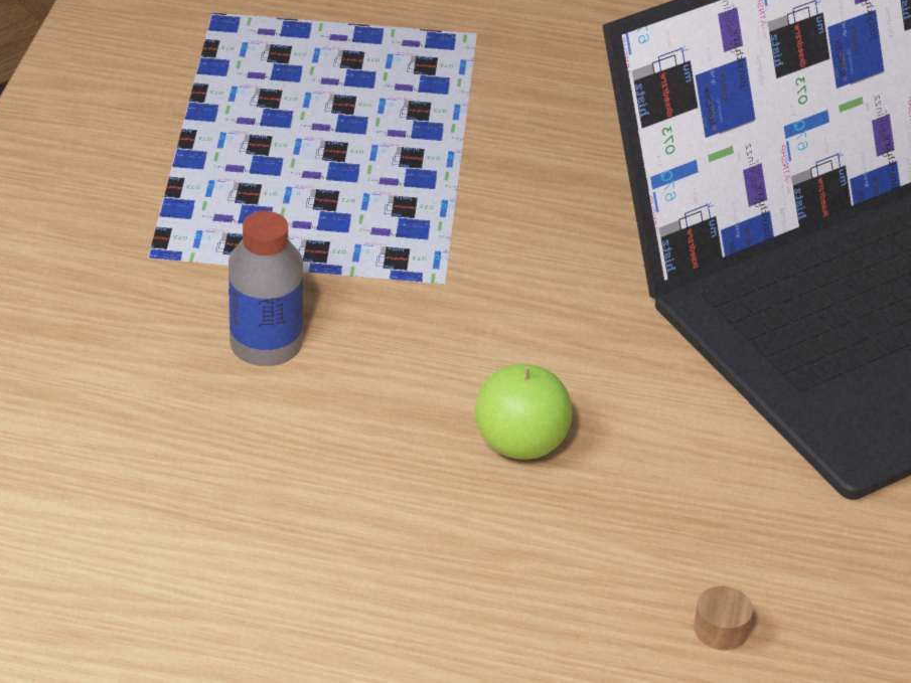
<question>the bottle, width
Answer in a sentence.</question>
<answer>It measures about 0.05 m.</answer>
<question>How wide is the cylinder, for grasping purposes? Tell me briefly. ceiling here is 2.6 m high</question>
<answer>Somewhere near 0.03 m.</answer>
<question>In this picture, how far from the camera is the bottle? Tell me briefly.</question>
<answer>About 1.7 m from the camera.</answer>
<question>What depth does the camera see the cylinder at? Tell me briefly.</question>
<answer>Approximately 1.55 m.</answer>
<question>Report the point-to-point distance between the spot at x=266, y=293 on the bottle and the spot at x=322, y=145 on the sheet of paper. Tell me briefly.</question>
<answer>Just about 0.25 m.</answer>
